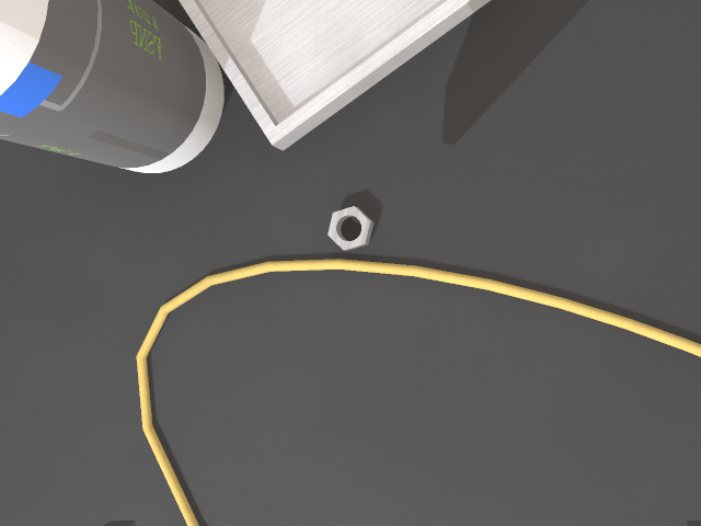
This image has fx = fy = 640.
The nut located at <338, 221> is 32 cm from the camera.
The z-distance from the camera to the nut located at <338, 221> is 32 cm.
